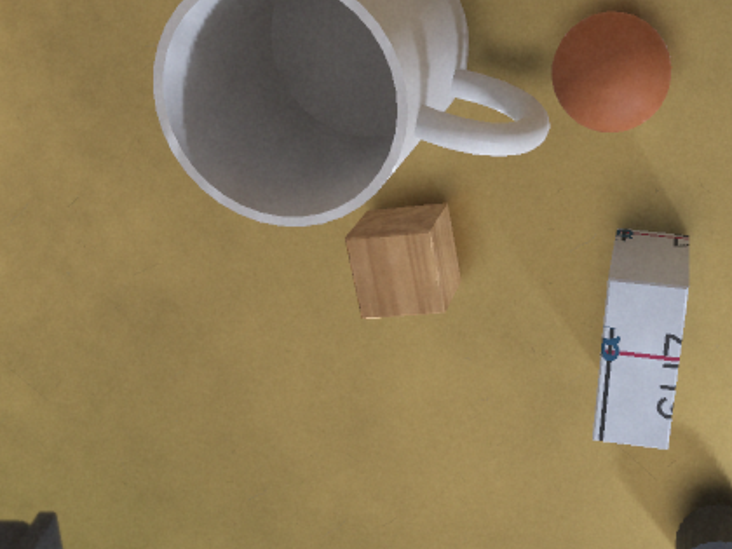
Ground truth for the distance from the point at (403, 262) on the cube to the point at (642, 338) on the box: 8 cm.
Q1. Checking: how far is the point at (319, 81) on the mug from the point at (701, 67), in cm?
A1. It comes to 12.3 cm.

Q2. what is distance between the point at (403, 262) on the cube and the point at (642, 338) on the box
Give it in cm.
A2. Straight line: 8 cm.

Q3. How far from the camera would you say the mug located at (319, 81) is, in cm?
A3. The camera is 36.6 cm from the mug located at (319, 81).

